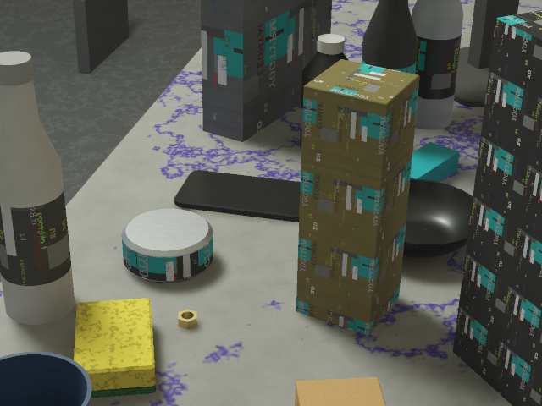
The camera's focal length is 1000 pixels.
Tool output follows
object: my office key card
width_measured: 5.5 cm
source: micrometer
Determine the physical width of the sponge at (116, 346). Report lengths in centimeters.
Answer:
about 6.1 cm
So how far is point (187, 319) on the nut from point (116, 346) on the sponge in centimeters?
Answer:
about 8.3 cm
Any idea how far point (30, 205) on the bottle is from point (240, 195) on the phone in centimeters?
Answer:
about 29.3 cm
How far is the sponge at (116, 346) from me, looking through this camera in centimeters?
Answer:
about 79 cm
